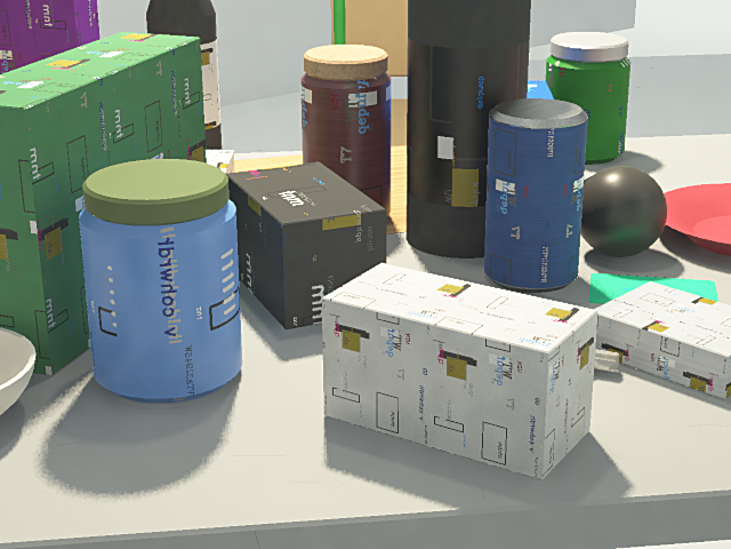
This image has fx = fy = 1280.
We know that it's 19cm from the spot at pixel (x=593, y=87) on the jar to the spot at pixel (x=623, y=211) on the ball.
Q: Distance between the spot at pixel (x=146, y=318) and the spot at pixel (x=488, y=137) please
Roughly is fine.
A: about 23cm
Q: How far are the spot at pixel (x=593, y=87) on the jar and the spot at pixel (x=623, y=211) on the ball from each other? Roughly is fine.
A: 19cm
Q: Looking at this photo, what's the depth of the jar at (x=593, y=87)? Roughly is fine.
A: about 83cm
